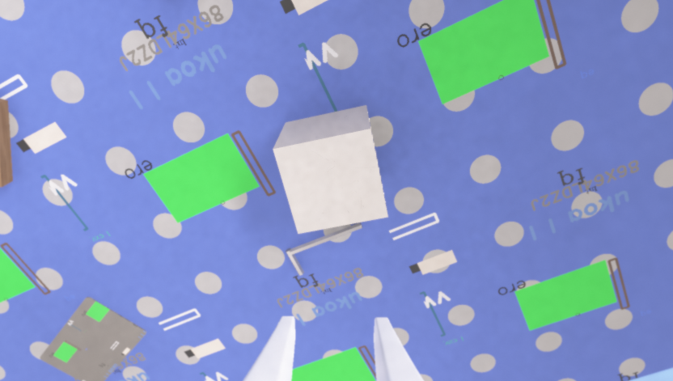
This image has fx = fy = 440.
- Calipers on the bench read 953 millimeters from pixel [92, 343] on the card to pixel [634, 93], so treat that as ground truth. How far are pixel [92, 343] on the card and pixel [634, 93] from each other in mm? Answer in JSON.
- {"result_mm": 953}
